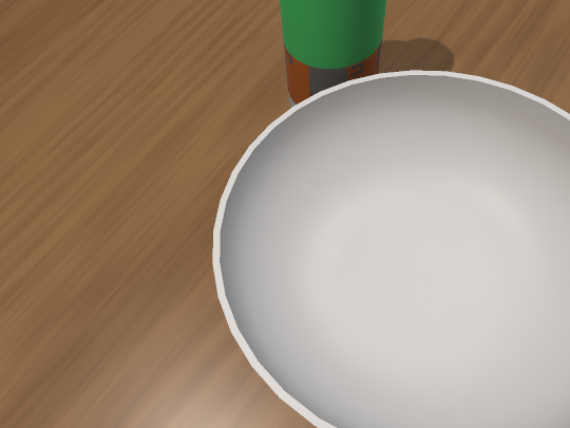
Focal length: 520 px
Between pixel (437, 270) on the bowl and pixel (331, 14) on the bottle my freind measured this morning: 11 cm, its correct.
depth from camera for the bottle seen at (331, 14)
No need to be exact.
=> 20 cm
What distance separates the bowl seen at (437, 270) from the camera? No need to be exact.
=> 22 cm
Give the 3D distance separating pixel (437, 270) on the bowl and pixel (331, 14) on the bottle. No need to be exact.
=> 11 cm
